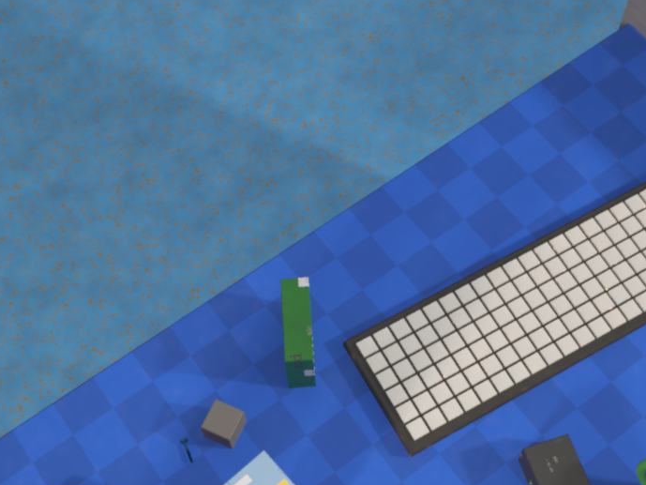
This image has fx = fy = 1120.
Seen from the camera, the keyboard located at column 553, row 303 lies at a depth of 1.118 meters.
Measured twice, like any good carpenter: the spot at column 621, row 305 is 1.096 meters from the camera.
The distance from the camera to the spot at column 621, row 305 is 1.096 meters.
